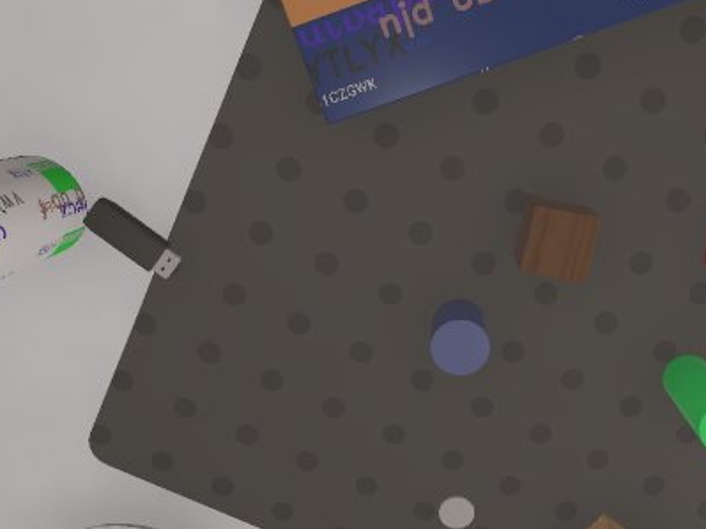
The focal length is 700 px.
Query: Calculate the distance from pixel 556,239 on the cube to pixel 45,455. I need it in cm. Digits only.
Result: 32.3
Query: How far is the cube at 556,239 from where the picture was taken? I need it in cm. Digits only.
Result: 33
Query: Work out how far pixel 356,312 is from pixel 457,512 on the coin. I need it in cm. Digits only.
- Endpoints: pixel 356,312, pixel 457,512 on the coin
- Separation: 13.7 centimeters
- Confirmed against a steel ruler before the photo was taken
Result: 13.7
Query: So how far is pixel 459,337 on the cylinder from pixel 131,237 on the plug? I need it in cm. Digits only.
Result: 17.8
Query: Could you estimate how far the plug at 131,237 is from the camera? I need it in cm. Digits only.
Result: 38.4
